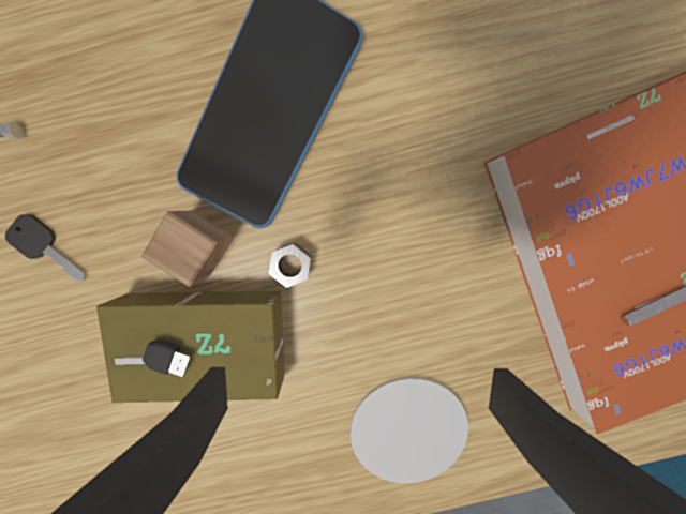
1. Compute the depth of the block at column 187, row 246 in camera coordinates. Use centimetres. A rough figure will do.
17 centimetres
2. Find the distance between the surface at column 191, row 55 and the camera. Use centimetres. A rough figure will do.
18 centimetres
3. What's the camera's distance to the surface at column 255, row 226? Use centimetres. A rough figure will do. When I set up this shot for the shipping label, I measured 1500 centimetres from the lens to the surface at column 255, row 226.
1500 centimetres can't be right. It looks like about 20 centimetres.
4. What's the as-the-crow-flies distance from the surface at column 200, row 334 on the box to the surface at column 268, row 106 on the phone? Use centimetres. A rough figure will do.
15 centimetres
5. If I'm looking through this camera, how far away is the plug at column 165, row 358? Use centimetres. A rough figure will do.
18 centimetres
